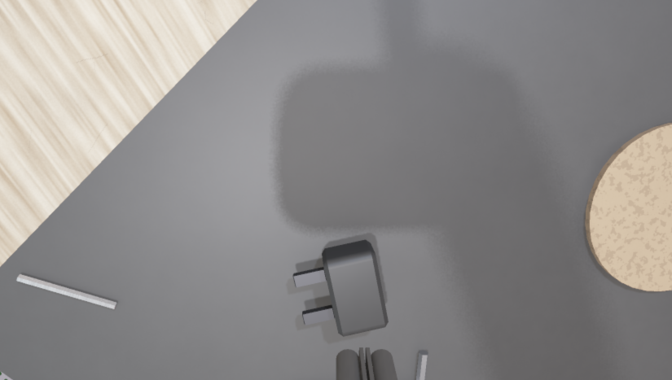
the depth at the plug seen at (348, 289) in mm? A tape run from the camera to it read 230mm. 230mm
